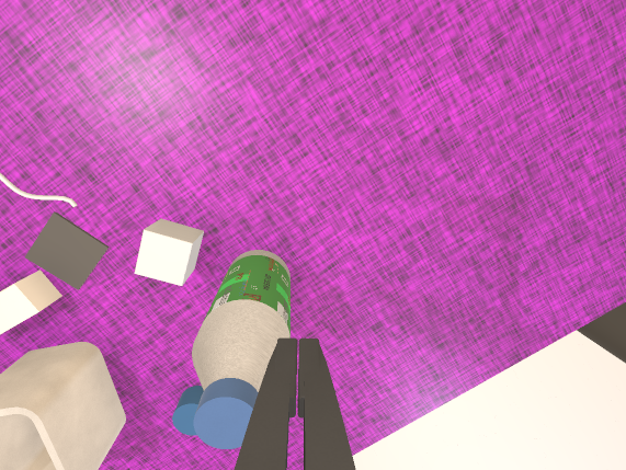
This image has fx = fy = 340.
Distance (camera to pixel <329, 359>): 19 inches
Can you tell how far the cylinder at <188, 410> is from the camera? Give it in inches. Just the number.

17.8

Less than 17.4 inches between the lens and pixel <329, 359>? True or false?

False.

